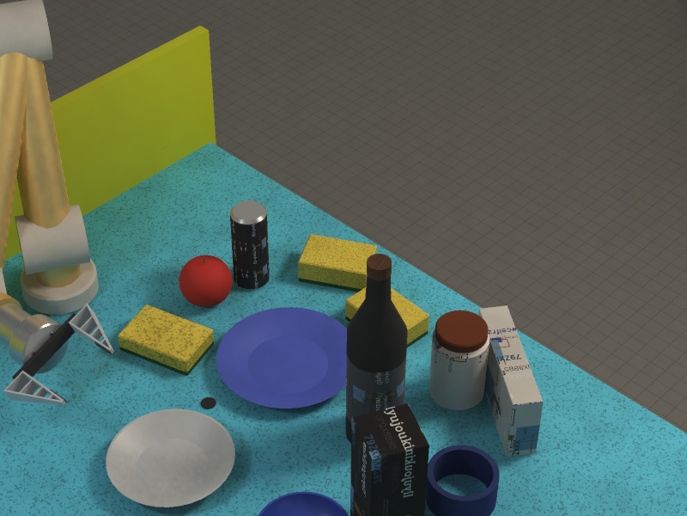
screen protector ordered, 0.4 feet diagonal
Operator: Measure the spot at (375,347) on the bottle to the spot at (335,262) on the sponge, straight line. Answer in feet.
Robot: 1.2
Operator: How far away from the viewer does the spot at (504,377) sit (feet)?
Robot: 6
